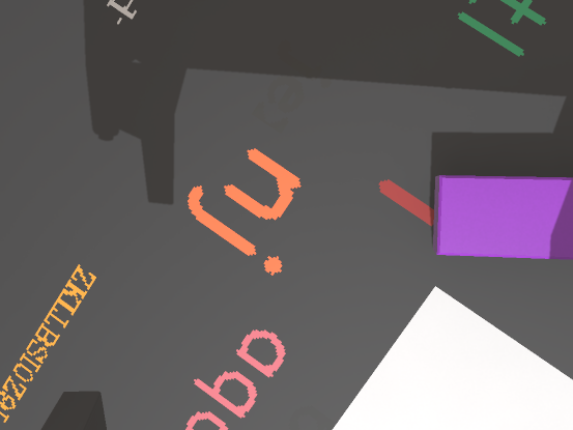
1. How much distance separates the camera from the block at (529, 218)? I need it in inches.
The block at (529, 218) has a depth from the camera of 6.4 inches.
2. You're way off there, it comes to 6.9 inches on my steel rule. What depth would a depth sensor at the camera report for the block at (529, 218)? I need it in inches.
The distance between the lens and the block at (529, 218) is 6.9 inches.
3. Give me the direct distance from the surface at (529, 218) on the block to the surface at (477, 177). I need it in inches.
The segment joining the surface at (529, 218) on the block and the surface at (477, 177) has a length of 0.7 inches.
